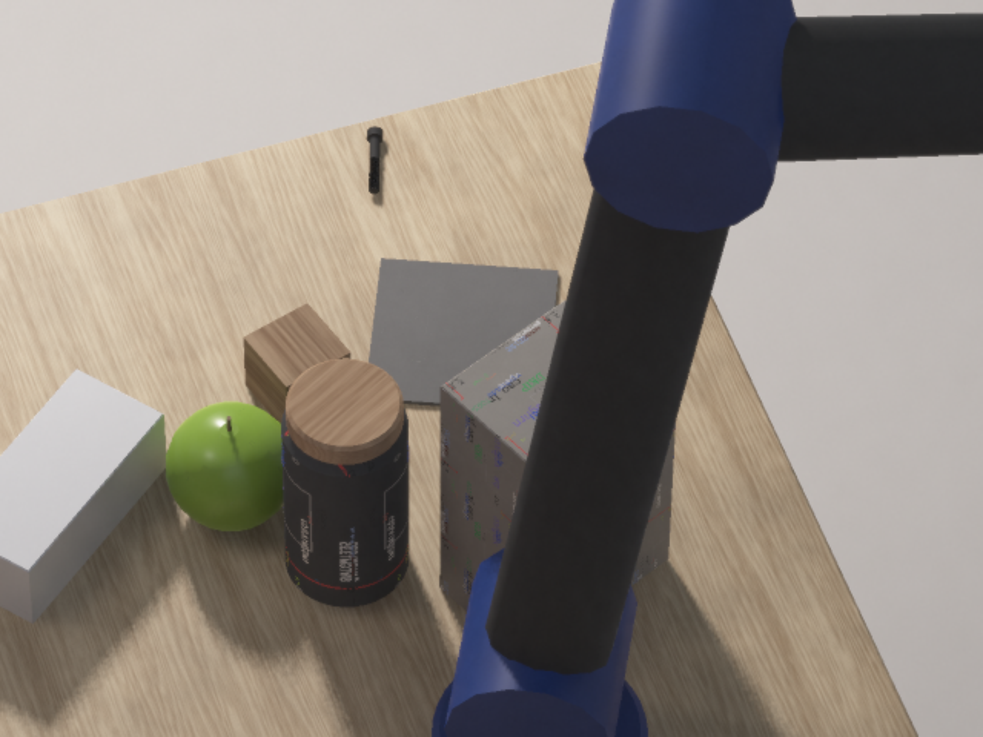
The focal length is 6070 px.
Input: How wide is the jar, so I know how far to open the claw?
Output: Around 0.06 meters, I'd say.
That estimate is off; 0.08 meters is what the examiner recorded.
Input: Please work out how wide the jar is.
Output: Using the given value, 0.08 meters.
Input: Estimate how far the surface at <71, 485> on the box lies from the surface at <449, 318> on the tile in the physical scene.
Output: I get 0.31 meters.
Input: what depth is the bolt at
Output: That's 4.22 meters.
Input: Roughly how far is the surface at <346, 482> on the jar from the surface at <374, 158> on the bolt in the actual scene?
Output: I get 0.41 meters.
